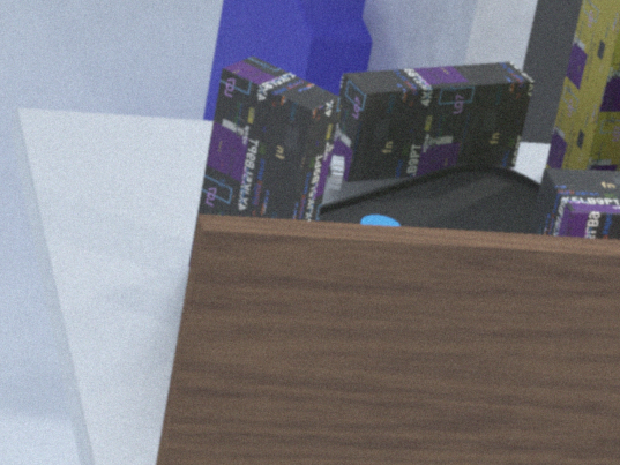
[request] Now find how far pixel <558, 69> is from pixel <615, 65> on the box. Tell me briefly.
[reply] Around 1.44 meters, point to point.
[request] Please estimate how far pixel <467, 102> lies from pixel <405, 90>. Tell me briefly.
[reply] Just about 0.07 meters.
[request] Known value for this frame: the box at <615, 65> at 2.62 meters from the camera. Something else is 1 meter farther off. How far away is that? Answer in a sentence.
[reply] Going by the figure you gave, it's 3.62 meters.
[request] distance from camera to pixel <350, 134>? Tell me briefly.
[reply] 2.64 meters.
